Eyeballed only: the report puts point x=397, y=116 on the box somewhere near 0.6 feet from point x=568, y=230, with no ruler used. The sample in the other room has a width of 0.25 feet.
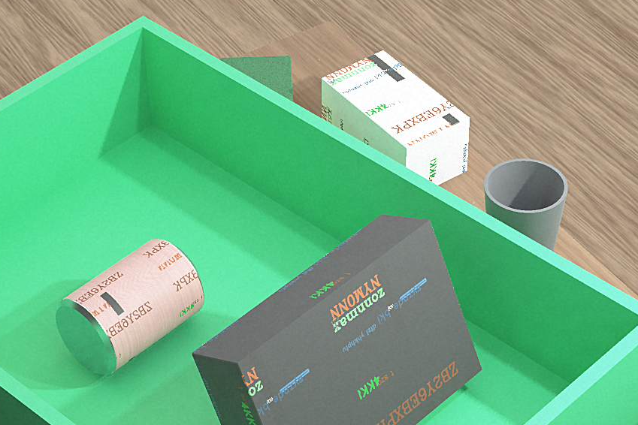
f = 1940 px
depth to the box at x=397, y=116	5.9 feet
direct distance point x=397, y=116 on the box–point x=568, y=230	4.3 feet
